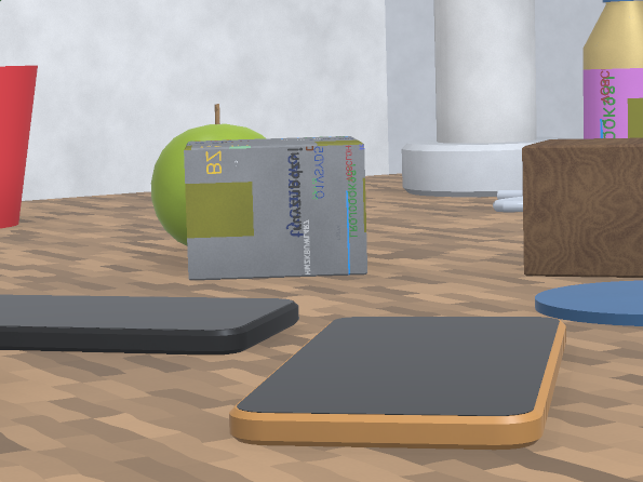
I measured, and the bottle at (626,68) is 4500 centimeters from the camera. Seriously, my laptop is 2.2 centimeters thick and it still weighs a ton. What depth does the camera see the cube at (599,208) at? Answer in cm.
71.3 centimeters.
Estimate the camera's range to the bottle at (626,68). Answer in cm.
About 110.2 centimeters, going by the photo. Is 4500 centimeters a typo?
